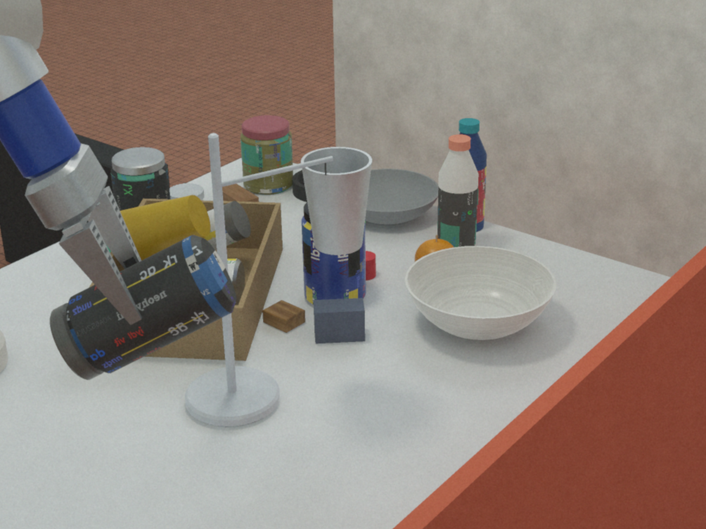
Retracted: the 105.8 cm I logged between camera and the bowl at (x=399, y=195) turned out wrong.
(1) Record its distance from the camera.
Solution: 183.4 cm.
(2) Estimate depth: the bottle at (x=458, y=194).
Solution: 161.1 cm.
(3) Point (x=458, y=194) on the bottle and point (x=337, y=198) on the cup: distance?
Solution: 39.5 cm.
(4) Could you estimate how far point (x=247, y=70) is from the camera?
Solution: 484.7 cm.
